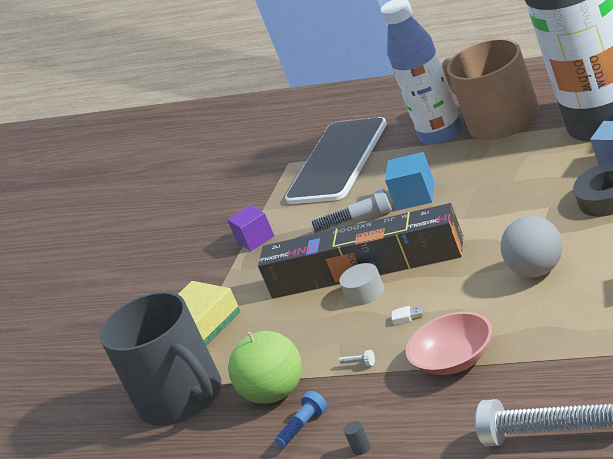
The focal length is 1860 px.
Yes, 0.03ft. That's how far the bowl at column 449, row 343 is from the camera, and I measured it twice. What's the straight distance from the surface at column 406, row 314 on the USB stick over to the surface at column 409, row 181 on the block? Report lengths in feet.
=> 0.6ft
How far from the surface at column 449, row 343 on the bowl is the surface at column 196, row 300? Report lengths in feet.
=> 0.9ft
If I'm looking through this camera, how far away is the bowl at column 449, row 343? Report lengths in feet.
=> It looks closer to 5.5ft, so I'd double-check that 0.03ft.
